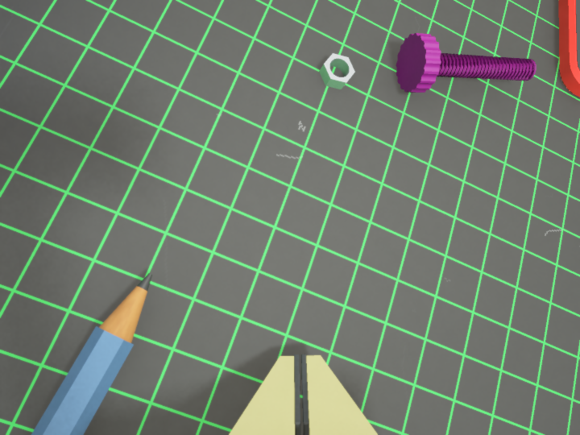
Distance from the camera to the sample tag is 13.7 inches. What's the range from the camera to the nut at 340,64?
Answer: 6.6 inches
